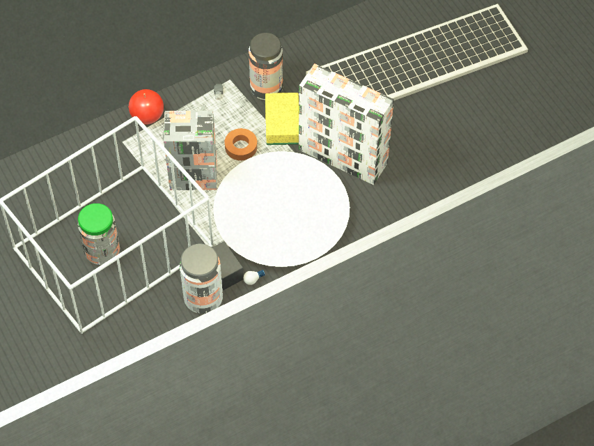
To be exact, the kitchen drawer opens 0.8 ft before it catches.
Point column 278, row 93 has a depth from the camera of 9.7 ft.
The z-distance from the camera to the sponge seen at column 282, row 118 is 9.5 ft.
